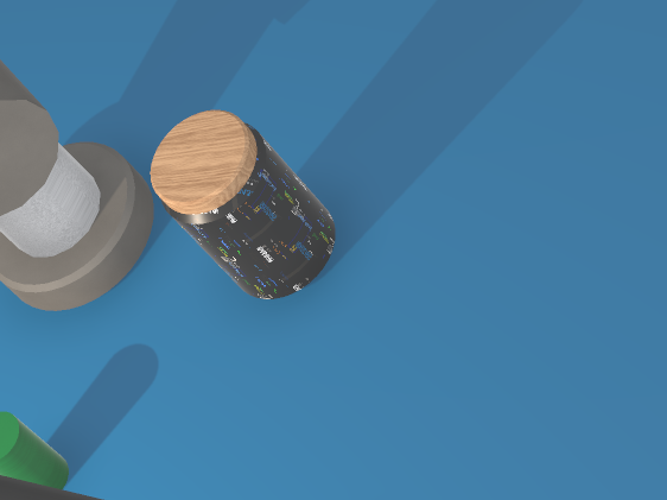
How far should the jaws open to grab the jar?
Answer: About 0.08 m.
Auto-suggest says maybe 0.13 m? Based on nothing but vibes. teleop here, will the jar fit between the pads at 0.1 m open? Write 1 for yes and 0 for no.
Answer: 1
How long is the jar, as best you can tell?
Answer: About 0.14 m.
